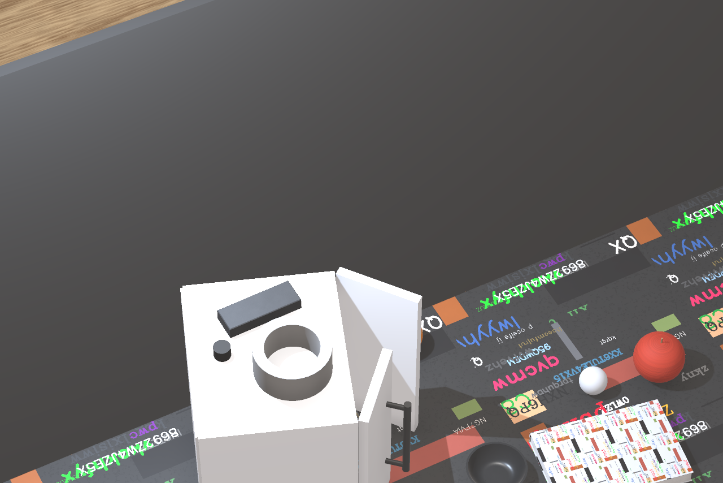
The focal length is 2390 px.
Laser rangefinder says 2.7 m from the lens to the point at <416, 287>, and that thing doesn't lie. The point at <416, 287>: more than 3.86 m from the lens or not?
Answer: no
